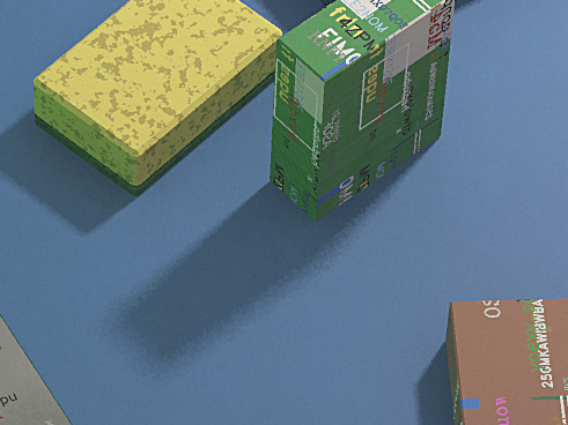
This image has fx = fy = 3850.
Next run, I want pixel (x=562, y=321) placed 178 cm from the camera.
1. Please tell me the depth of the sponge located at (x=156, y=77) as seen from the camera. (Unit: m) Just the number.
1.59
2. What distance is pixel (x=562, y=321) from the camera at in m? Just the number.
1.52
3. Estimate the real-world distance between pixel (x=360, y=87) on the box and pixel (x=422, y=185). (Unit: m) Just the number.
0.08
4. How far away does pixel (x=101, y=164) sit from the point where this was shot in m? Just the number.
1.59
